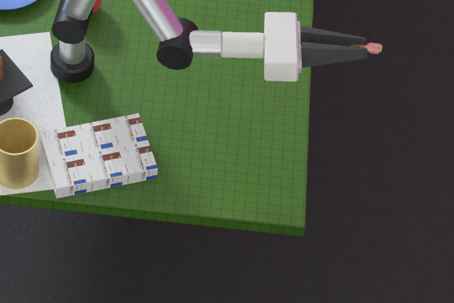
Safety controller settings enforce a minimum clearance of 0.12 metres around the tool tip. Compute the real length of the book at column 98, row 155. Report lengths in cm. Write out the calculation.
Depth ≈ 257.5 cm
Edges: (47, 165), (149, 145)
Apparent size = √((149 − 47)² + (165 − 145)²) = 104 px
Focal length ≈ 1560 px
Actual size = depth × apparent size / focal length = 257.5 × 104 / 1560 = 17.2 cm
